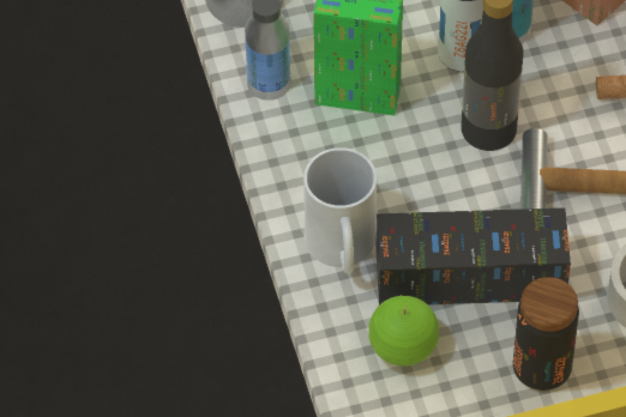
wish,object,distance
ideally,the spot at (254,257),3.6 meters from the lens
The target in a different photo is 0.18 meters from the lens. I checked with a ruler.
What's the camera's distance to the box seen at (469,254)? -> 3.02 meters
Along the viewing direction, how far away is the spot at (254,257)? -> 4.15 meters
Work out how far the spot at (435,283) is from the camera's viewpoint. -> 3.04 meters
